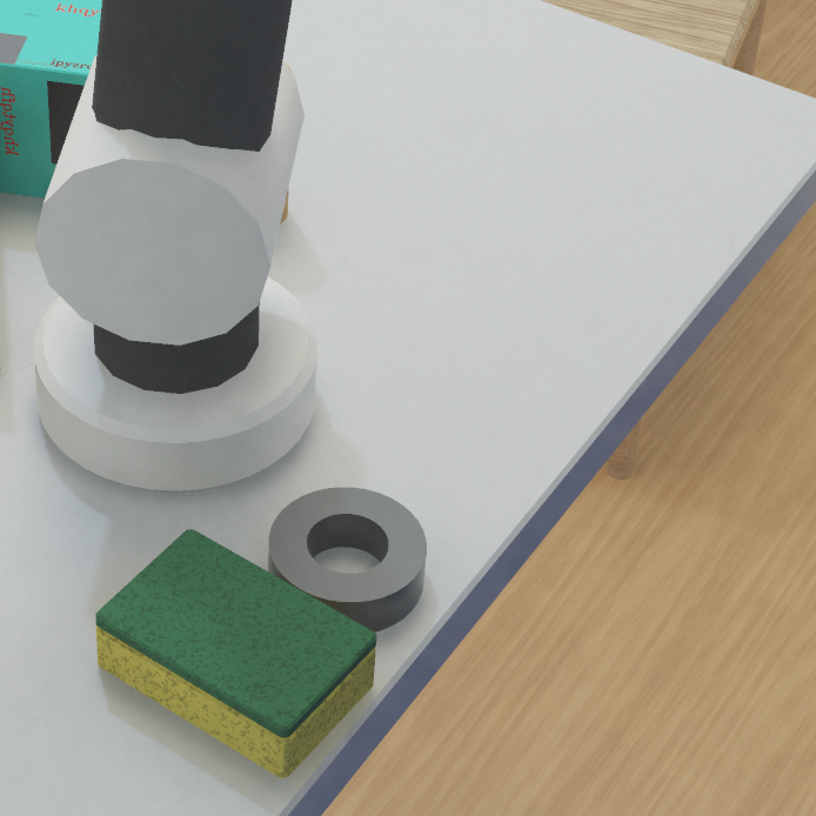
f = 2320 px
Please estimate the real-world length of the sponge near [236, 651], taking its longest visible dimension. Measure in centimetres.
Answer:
9.4 cm
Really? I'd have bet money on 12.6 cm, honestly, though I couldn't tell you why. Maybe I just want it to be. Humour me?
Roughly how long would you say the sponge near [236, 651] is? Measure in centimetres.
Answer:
9.4 cm
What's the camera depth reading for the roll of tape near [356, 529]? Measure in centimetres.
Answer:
91.9 cm
